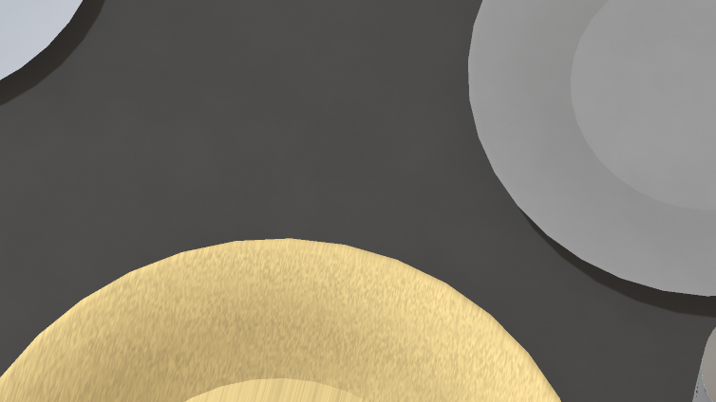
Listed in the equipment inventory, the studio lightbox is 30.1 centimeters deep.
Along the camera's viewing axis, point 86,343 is 94.4 centimeters out.
